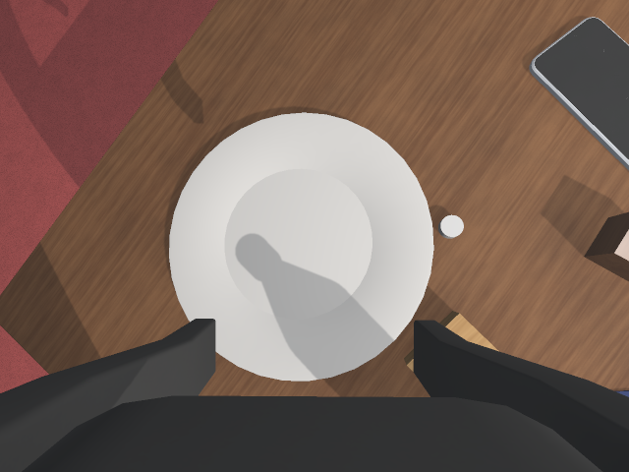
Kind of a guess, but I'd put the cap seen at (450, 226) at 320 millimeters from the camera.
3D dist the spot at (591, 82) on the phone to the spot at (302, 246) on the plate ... 303 millimeters.
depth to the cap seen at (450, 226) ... 327 millimeters.
